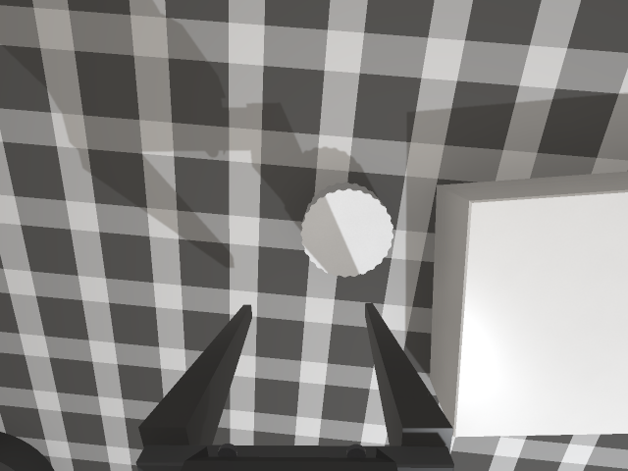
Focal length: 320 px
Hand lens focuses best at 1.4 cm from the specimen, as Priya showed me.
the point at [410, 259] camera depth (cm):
18.3
